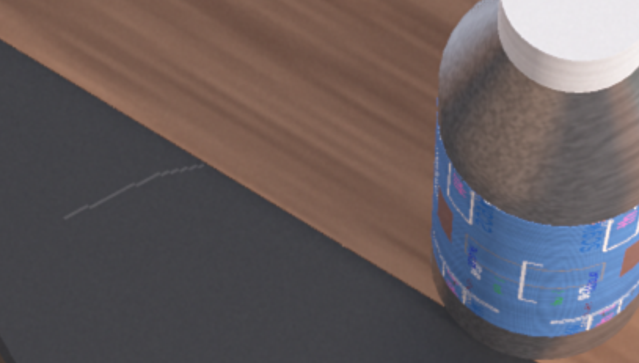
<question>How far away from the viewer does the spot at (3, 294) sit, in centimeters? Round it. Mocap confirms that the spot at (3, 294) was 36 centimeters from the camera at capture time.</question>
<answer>The distance from the camera to the spot at (3, 294) is 36 centimeters.</answer>
